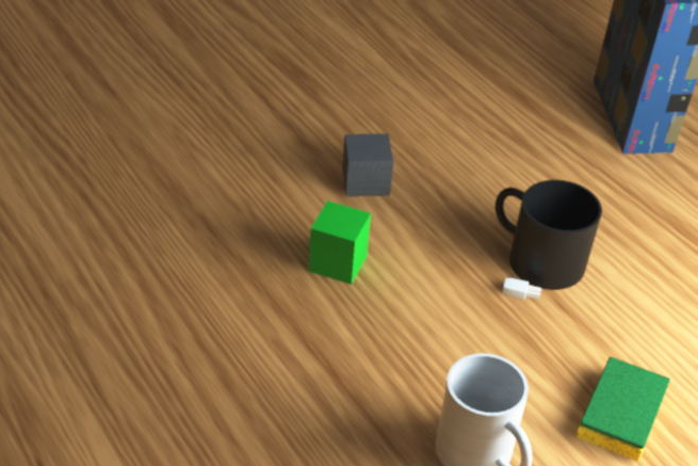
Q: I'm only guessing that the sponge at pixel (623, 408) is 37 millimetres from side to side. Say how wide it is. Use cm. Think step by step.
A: Depth ≈ 118.6 cm
Endpoints: (592, 395), (654, 420)
Apparent size = sqrt((654 - 592)^2 + (420 - 395)^2) = 67 px
Focal length ≈ 1170 px
Physical size = depth * apparent size / focal length = 118.6 * 67 / 1170 = 6.8 cm
